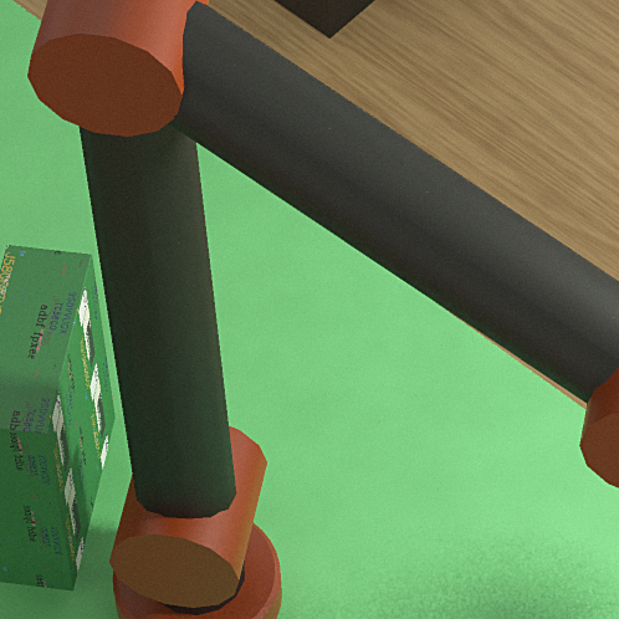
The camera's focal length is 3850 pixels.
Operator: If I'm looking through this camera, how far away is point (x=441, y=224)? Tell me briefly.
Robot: Estimated at 2.36 meters.
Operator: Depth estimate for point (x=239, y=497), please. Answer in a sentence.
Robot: That's 2.82 meters.
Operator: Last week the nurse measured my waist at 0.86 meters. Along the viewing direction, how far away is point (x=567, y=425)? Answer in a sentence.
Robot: Its depth is about 3.02 meters.
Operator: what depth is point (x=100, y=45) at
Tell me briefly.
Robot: Approximately 2.33 meters.
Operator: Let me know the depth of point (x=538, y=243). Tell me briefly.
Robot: Looks like 2.37 meters.
